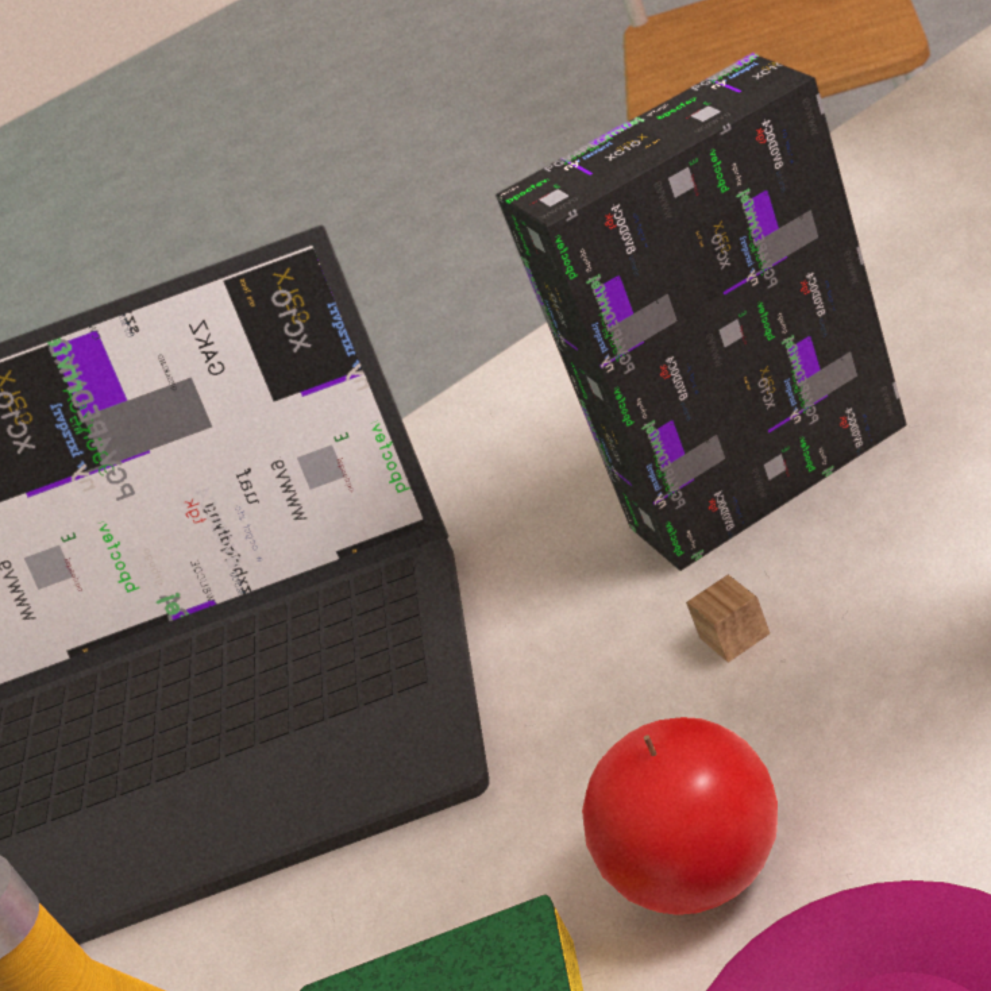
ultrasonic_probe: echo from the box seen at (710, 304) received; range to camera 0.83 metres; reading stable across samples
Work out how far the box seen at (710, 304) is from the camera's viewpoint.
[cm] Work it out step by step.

Depth ≈ 83.0 cm (from the question)
So the depth is 83.0 cm.
